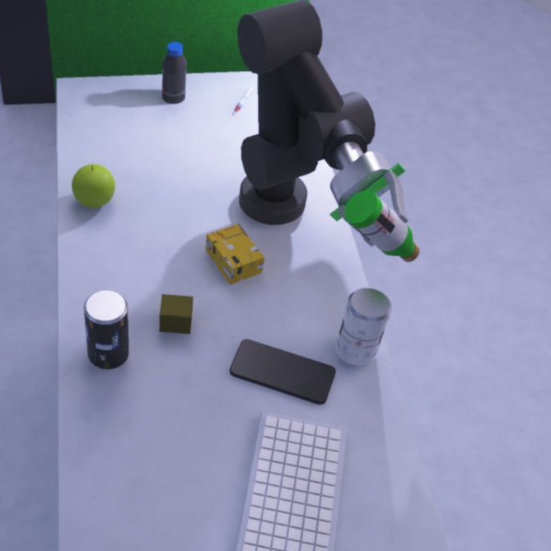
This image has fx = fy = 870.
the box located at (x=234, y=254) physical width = 0.07 m
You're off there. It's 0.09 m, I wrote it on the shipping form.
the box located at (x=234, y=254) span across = 0.09 m
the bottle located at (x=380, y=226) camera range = 1.54 m
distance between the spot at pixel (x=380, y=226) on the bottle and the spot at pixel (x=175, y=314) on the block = 0.43 m
